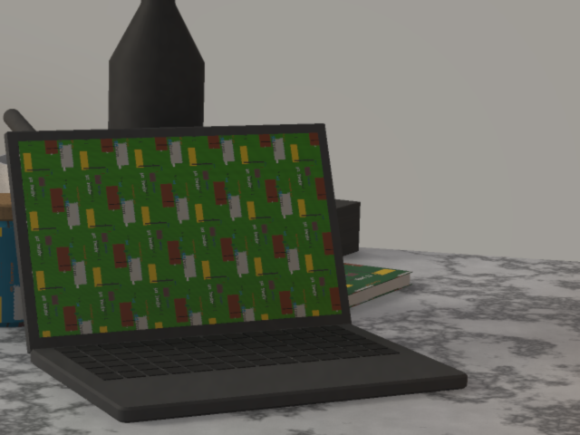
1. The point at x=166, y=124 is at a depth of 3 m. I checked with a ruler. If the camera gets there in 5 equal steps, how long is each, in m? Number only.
0.6
